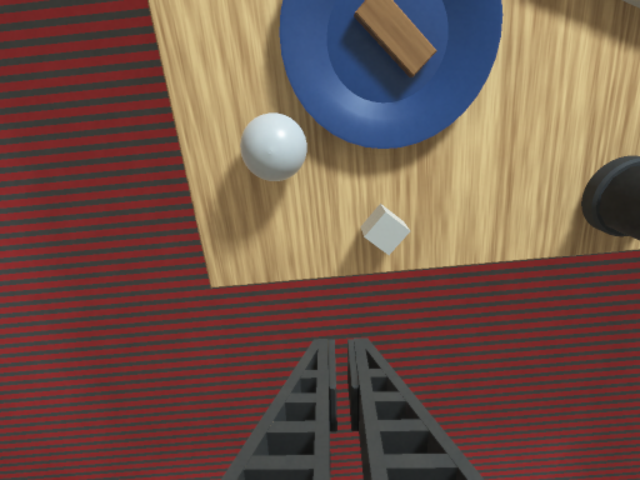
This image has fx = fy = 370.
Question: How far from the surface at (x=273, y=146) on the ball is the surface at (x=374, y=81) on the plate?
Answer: approximately 5.2 in

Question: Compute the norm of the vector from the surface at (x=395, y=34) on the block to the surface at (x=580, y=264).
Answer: approximately 44 in

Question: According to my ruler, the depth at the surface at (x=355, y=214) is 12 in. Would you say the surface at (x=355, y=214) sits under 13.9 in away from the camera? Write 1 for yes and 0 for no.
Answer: 1

